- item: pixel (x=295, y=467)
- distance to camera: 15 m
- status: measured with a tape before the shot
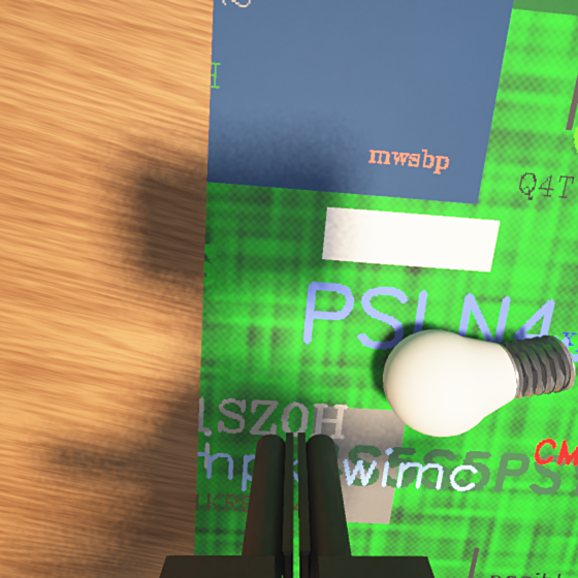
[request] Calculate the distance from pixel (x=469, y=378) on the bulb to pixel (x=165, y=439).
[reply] About 10 cm
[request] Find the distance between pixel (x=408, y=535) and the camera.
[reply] About 15 cm
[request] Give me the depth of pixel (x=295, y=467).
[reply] That 15 m doesn't fit this picture. I'd estimate 15 cm.
